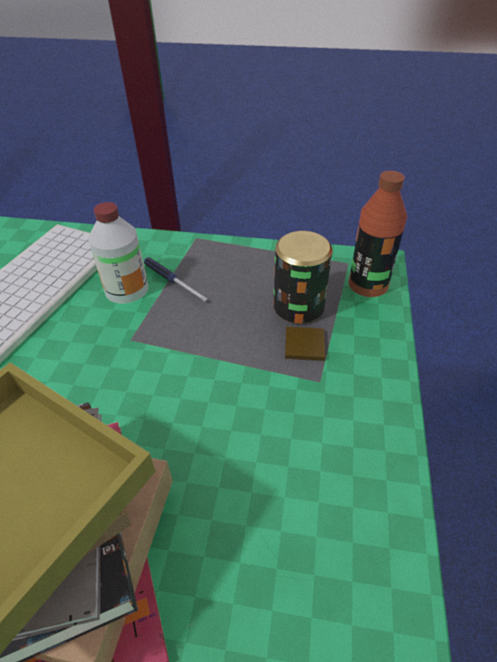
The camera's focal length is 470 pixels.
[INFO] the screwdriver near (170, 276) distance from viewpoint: 715 millimeters.
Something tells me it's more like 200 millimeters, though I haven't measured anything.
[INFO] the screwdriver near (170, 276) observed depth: 715 millimeters.
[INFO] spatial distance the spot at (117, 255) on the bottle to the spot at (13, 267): 213 millimeters.
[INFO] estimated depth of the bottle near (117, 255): 632 millimeters.
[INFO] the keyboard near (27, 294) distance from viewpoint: 687 millimeters.
